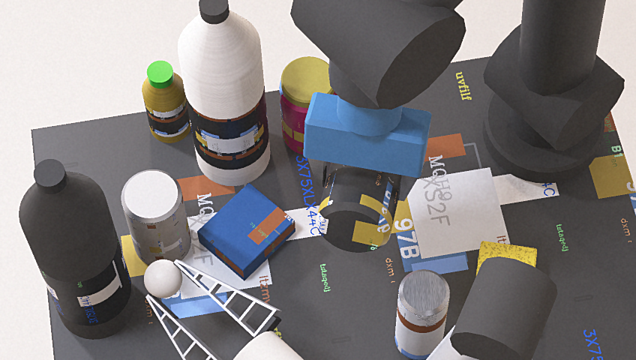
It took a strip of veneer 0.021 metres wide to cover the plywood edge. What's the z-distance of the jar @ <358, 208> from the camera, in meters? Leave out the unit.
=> 1.45
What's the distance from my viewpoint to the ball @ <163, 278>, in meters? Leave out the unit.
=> 1.51
